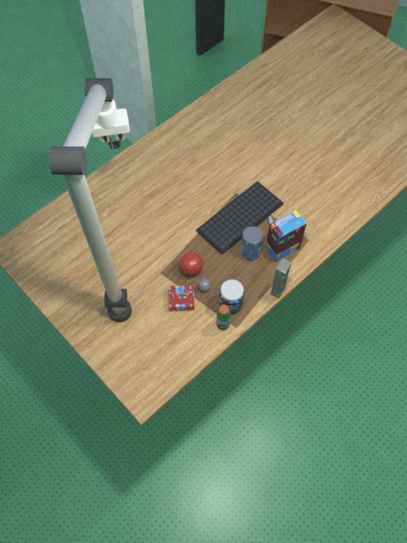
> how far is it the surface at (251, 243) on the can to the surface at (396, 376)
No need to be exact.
4 feet
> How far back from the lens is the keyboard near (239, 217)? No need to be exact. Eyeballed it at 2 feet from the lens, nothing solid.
7 feet
